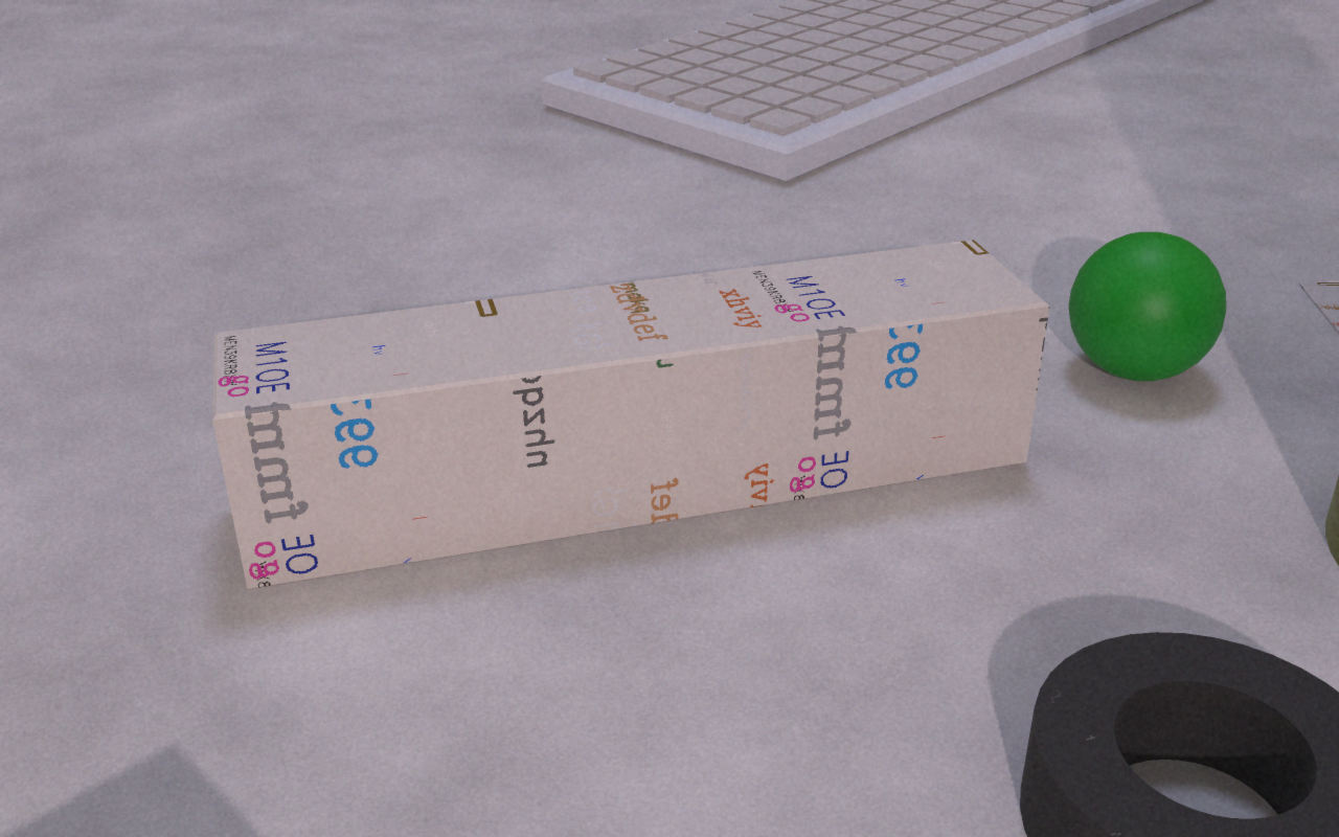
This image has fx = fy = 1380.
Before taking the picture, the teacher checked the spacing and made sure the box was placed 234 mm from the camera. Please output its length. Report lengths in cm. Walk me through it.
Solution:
Distance = 23.4 cm (given)
Edge pixels: (221, 462), (1045, 328)
Size in pixels = √((1045 − 221)² + (462 − 328)²) = 835 px
Physical size = distance × size in pixels / focal length = 23.4 × 835 / 1380 = 14.2 cm
